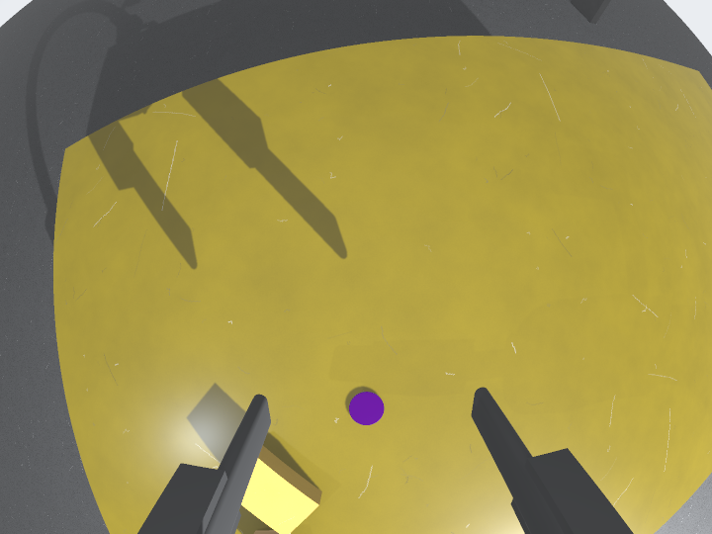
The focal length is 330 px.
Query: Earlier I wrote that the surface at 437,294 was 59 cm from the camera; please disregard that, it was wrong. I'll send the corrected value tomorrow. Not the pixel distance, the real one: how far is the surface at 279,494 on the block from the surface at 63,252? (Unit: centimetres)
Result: About 27.1 cm.
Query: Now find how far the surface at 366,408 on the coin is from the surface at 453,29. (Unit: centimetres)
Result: About 147.6 cm.
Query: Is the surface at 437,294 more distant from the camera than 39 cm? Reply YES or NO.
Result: NO.
